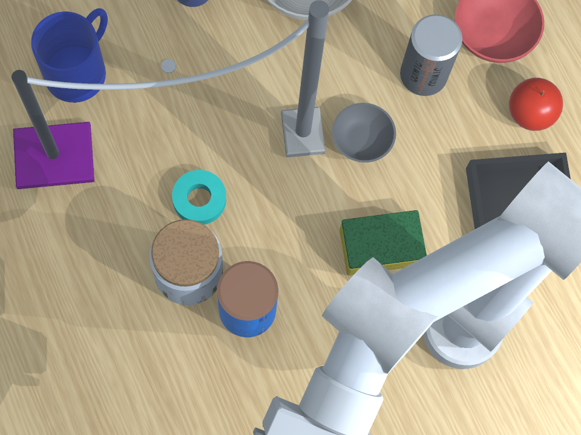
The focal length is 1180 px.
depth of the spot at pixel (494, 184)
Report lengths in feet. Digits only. 5.2
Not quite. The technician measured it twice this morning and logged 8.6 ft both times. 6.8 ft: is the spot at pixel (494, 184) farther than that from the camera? Yes
